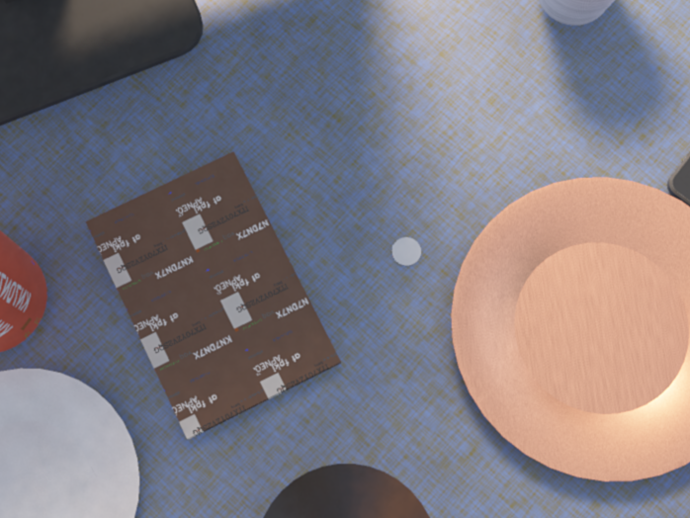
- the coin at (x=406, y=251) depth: 74.9 centimetres
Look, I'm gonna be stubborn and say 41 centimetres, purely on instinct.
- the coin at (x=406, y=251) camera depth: 74.9 centimetres
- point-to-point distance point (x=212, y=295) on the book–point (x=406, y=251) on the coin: 14.8 centimetres
